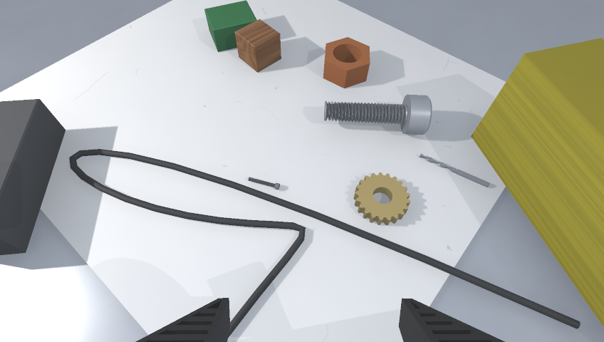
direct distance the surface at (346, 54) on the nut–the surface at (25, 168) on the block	26.2 centimetres
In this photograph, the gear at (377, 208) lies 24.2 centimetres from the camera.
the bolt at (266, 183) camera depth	25.7 centimetres
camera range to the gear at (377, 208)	24.2 centimetres
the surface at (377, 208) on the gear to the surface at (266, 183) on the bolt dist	8 centimetres
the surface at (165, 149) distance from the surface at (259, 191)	8.5 centimetres
